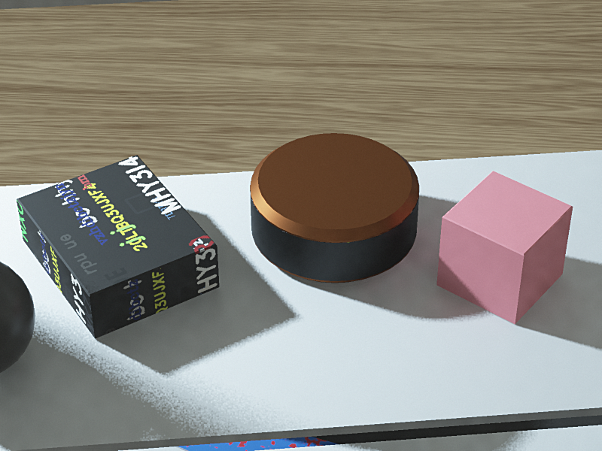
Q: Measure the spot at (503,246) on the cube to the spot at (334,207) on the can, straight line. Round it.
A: Just about 3 inches.
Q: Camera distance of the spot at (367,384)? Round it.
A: Its depth is about 26 inches.
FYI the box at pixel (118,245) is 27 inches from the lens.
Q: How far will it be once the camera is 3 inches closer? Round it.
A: That would be 24 inches.
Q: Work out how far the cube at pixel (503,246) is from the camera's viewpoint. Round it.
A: It's 26 inches away.
